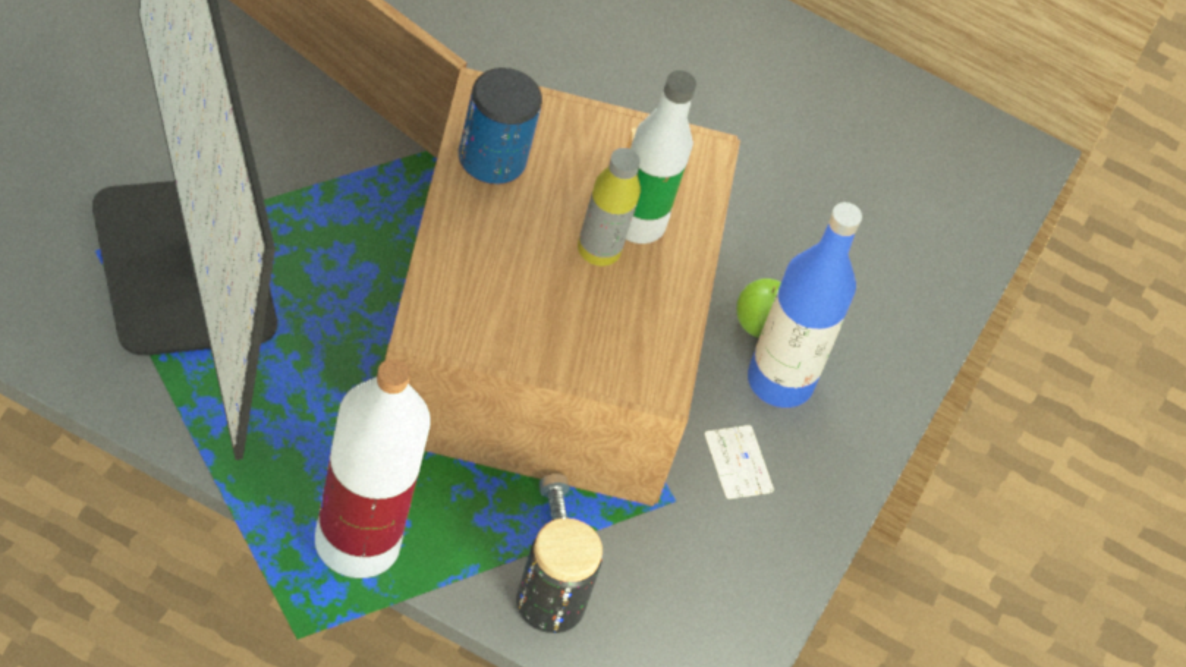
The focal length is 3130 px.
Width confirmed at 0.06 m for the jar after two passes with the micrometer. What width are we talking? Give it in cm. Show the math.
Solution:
Physical size ≈ 6.0 cm (your figure)
So the width is 6.0 cm.
